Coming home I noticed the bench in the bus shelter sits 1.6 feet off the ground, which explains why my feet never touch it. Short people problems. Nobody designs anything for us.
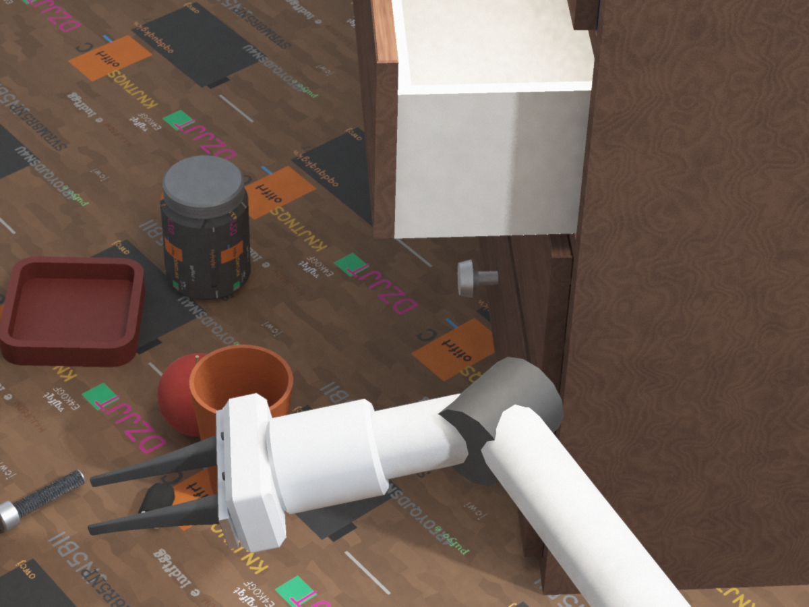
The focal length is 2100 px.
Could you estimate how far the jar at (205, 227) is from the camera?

5.1 feet

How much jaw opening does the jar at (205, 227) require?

0.2 feet

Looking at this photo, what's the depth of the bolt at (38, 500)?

4.7 feet

